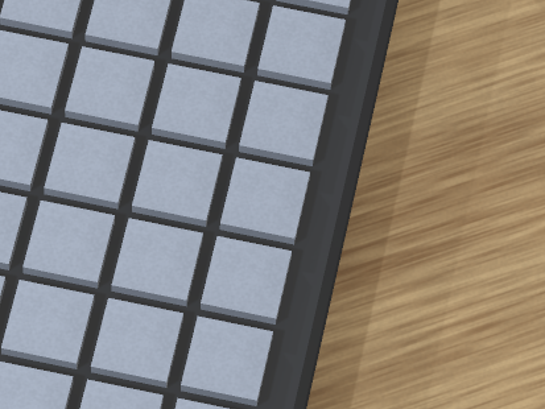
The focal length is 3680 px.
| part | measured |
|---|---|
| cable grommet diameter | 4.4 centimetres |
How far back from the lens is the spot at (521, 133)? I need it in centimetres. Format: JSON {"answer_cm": 80.2}
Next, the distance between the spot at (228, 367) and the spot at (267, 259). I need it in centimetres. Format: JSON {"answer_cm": 2.6}
